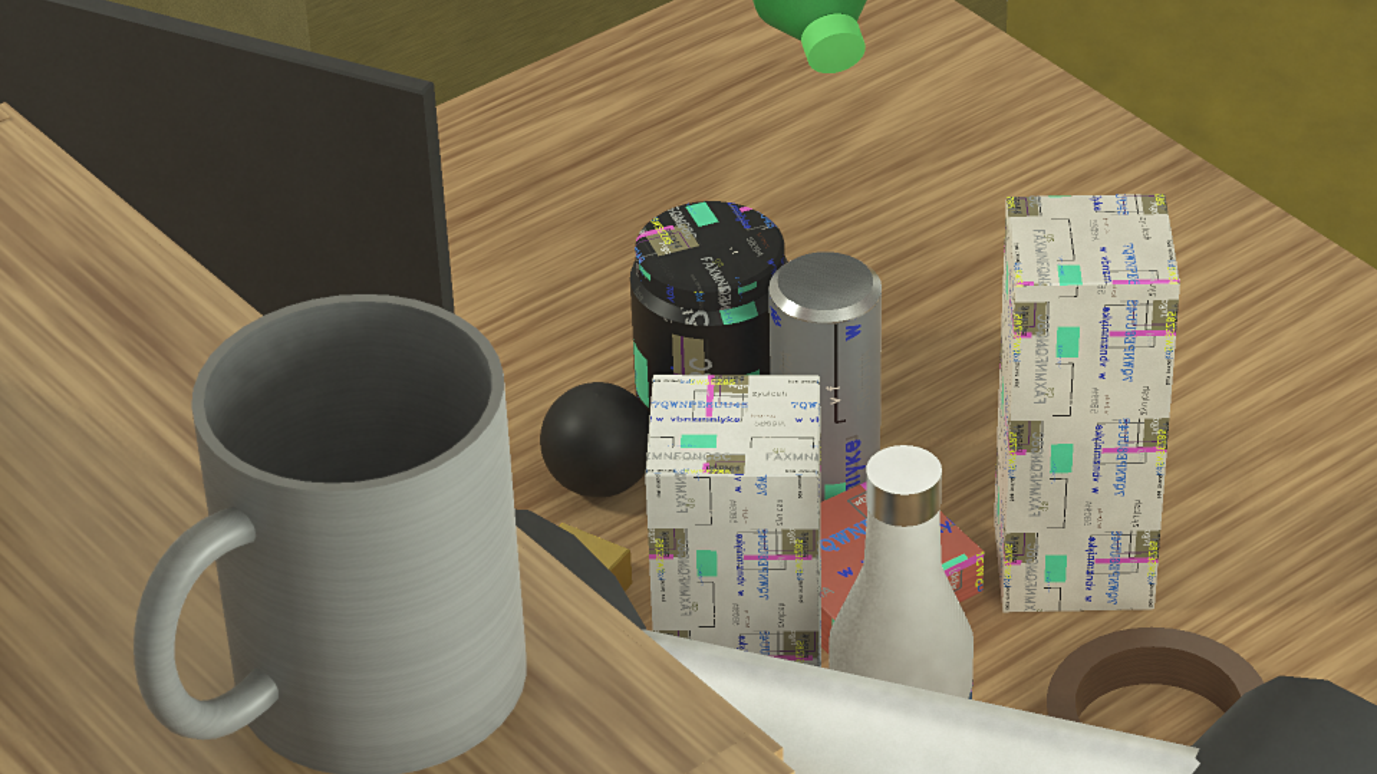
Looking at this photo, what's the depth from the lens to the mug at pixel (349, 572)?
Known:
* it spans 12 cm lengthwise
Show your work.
Actual span ≈ 12.0 cm (from the question)
Edge pixels: (301, 765), (417, 301)
Apparent span = √((417 − 301)² + (765 − 301)²) = 478 px
Focal length ≈ 3490 px
Distance = focal length × actual span ÷ apparent span = 3490 × 12.0 ÷ 478 = 87.6 cm
